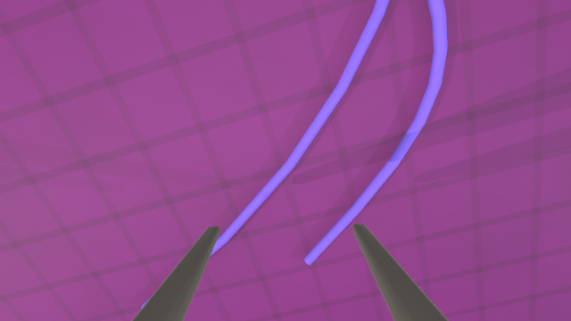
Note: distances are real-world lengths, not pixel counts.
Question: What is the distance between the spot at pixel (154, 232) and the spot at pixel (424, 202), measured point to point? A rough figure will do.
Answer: ~18cm

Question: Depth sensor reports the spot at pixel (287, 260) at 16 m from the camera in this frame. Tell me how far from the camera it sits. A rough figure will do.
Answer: I think there's been a mix-up: it looks like 16cm, not 16 m.

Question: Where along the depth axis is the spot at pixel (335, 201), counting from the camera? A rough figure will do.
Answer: ~14cm

